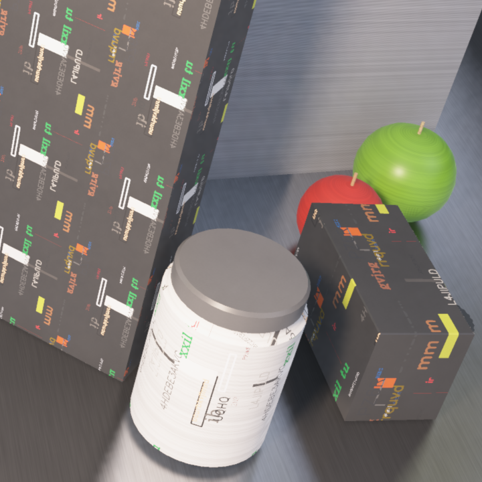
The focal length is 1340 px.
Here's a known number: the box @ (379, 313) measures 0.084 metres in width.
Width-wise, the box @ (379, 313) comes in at 0.084 metres.
